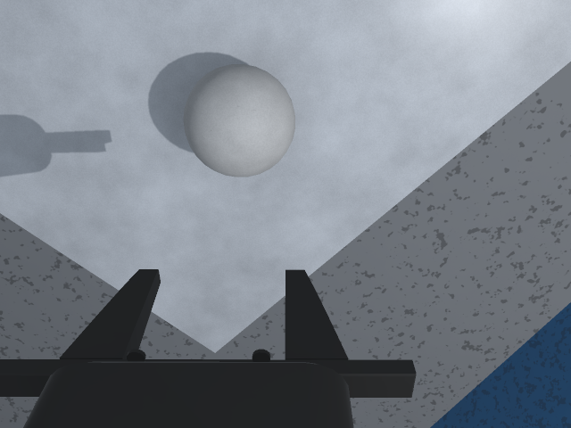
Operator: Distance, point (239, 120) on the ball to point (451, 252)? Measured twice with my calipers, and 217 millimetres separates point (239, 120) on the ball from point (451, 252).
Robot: 217 millimetres
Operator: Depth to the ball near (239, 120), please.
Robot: 265 millimetres
